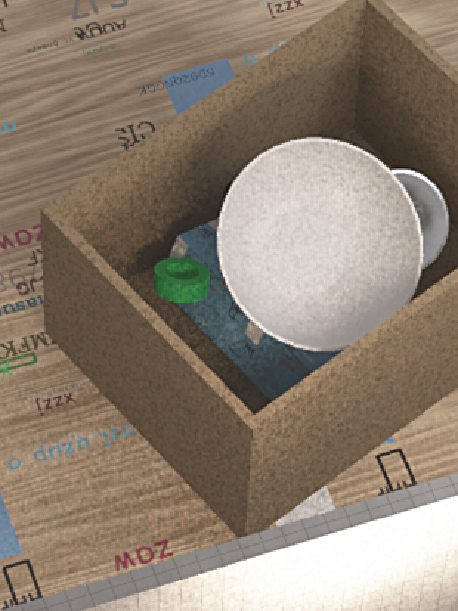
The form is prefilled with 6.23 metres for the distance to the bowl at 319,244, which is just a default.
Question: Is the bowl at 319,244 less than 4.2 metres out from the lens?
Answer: yep

